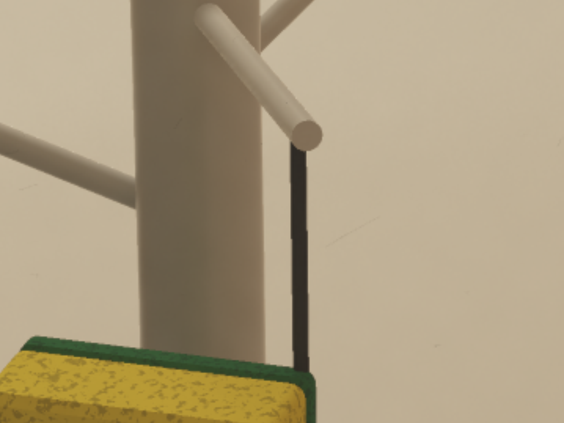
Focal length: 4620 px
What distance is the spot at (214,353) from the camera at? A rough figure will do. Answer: 100 cm
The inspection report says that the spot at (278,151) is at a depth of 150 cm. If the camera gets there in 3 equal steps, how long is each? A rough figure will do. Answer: 50 cm
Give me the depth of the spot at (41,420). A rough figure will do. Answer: 89 cm
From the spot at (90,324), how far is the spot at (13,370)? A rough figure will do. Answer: 48 cm
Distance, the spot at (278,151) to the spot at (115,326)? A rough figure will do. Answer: 14 cm
